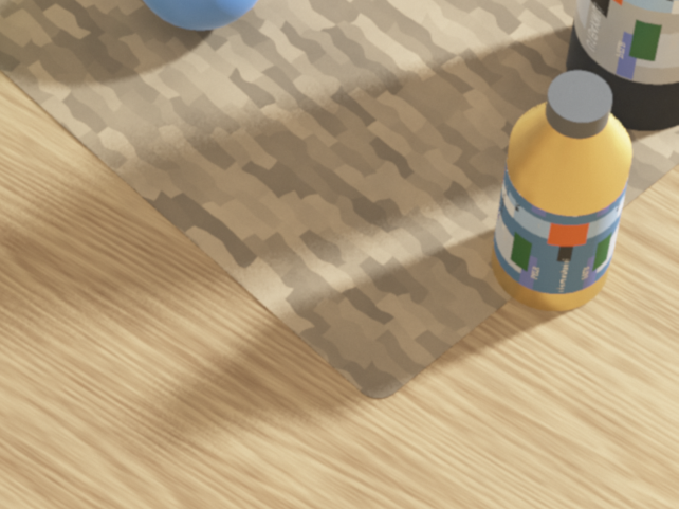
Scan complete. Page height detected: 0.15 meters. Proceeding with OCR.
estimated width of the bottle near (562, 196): 0.06 meters.
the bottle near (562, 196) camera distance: 1.93 meters.
